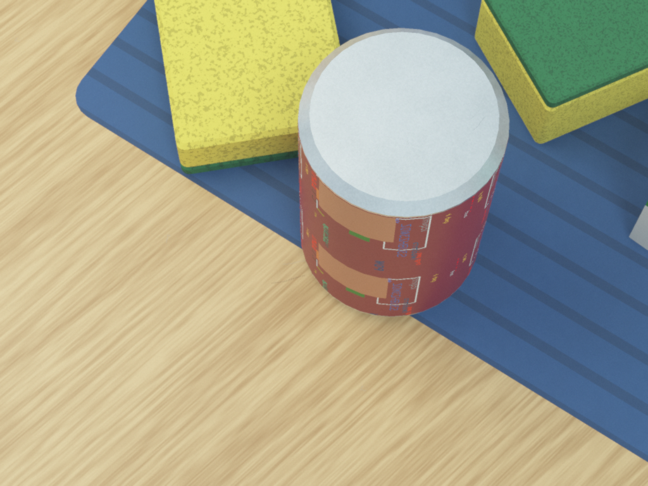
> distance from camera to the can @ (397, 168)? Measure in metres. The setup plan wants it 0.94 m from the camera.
0.497 m
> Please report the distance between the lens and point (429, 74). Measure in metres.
0.511 m
